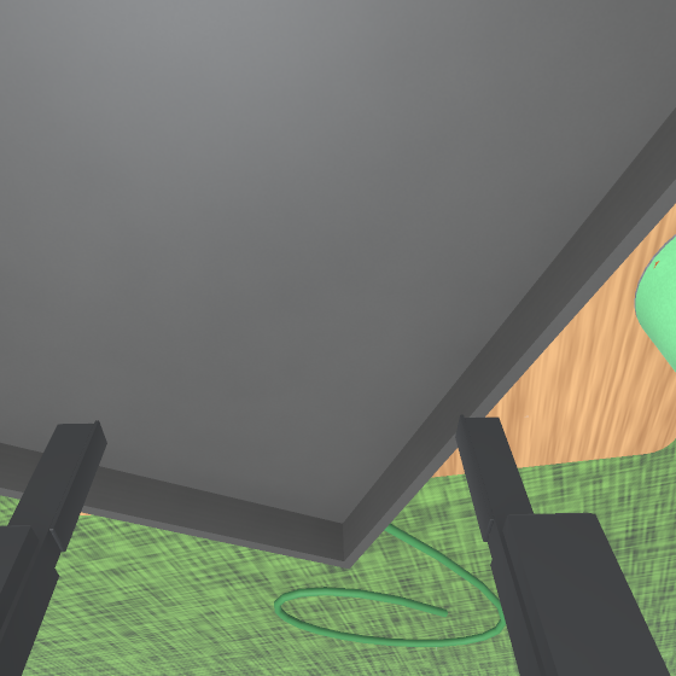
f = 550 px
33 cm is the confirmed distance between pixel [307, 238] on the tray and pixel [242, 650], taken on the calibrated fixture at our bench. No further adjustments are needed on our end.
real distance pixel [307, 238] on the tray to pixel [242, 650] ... 33 cm
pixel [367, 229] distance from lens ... 17.7 cm
